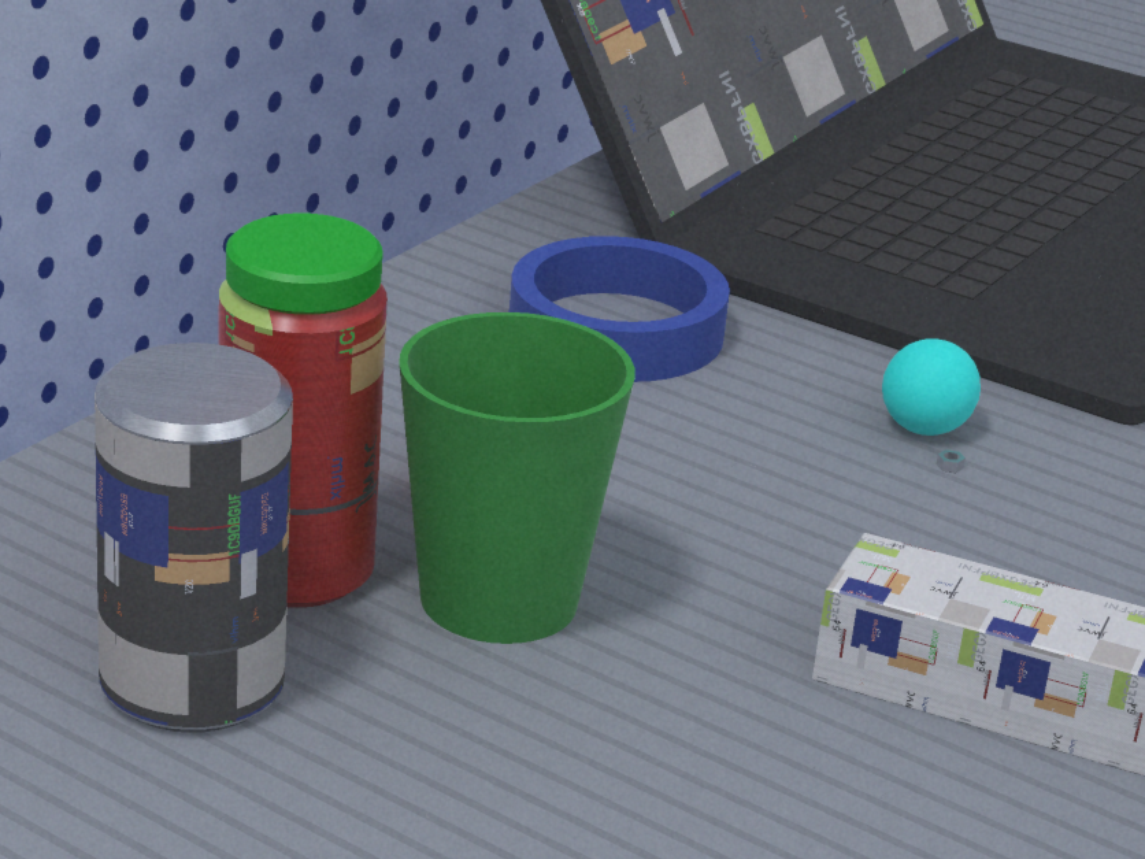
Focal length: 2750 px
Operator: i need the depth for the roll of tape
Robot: Somewhere near 1247 millimetres.
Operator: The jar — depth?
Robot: The depth is 967 millimetres.
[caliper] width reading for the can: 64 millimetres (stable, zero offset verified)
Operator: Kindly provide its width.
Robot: 64 millimetres wide.
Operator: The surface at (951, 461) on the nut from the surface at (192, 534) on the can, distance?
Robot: I get 369 millimetres.
